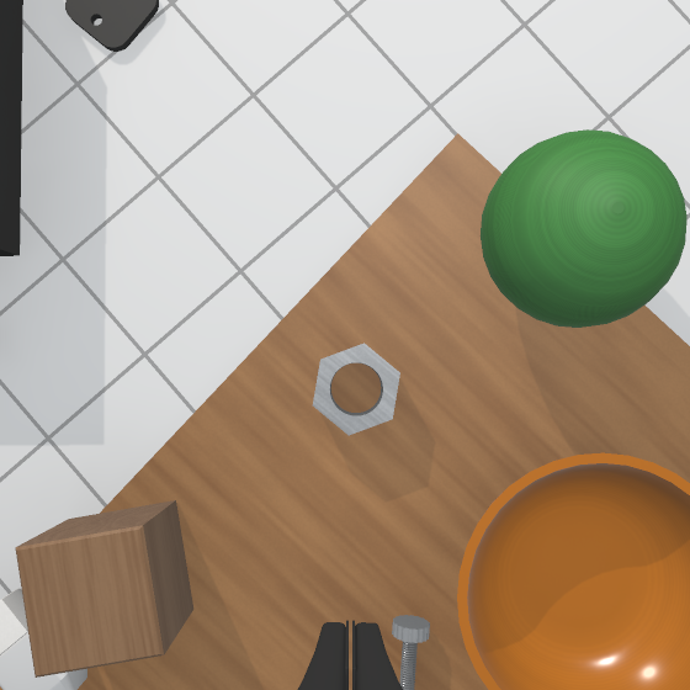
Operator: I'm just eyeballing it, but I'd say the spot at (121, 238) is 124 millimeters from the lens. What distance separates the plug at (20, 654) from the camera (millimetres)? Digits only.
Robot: 199
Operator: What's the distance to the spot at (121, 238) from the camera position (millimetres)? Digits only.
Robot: 224
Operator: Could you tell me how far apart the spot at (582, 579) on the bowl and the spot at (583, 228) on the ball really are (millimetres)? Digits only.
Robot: 117
